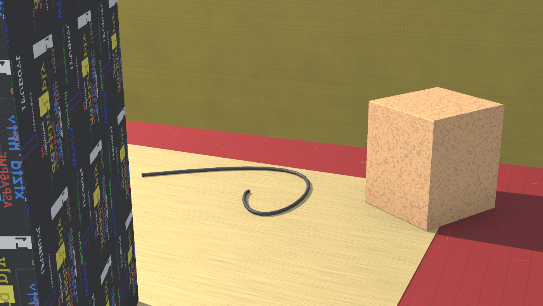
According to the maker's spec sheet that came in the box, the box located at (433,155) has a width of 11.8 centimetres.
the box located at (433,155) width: 11.8 centimetres
